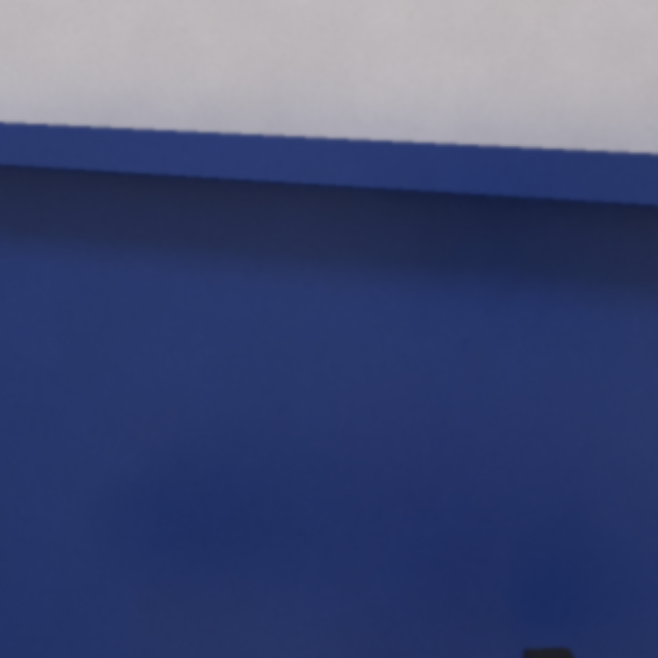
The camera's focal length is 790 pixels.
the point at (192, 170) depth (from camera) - 132 mm
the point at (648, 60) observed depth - 127 mm
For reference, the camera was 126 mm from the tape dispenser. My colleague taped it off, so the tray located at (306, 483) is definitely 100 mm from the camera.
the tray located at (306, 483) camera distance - 100 mm
